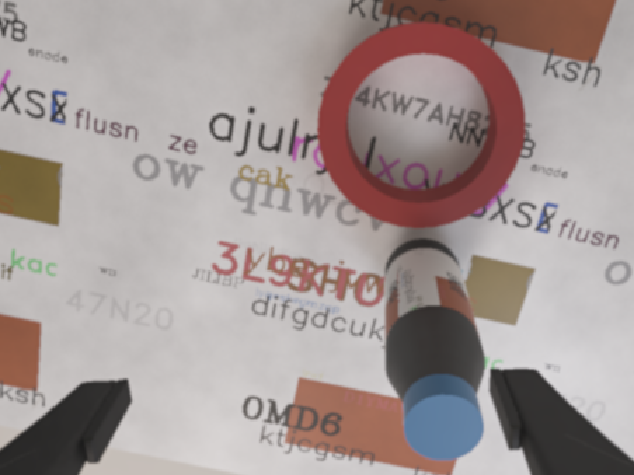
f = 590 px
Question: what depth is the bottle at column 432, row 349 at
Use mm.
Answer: ~242 millimeters

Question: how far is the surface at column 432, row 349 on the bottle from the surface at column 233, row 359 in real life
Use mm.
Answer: ~176 millimeters

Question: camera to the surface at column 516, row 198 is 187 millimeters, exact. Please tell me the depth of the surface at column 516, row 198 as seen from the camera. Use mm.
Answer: 187 millimeters

